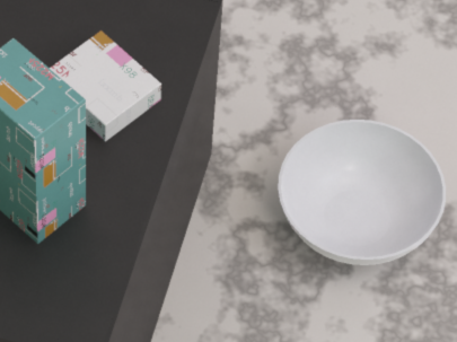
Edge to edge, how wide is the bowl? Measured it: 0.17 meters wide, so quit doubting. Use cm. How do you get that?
True span = 17.0 cm (your figure)
Answer: 17.0 cm
